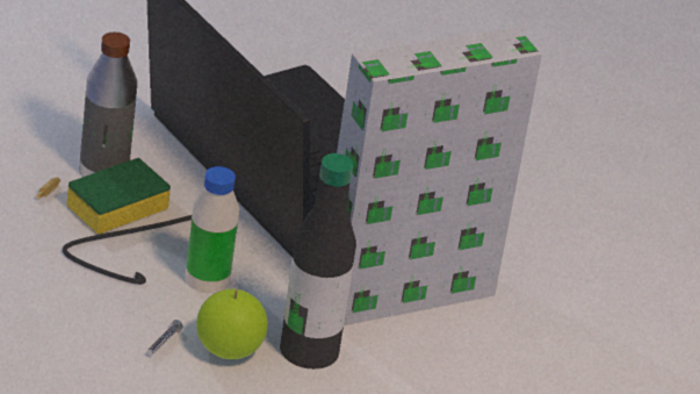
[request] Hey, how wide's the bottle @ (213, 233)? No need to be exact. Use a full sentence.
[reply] The width of the bottle @ (213, 233) is 5 centimeters.
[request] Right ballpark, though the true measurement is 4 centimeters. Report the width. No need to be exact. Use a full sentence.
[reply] In reality, the bottle @ (213, 233) is 4 centimeters wide.
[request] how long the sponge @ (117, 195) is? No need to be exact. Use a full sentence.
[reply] Along its longest axis, the sponge @ (117, 195) measures 9 centimeters.
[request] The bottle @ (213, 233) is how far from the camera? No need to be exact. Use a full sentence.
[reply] Seen from the camera, the bottle @ (213, 233) lies at a depth of 244 centimeters.
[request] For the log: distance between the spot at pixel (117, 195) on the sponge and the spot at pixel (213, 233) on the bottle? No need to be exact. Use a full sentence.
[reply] The vector from the spot at pixel (117, 195) on the sponge to the spot at pixel (213, 233) on the bottle has a length of 13 centimeters.
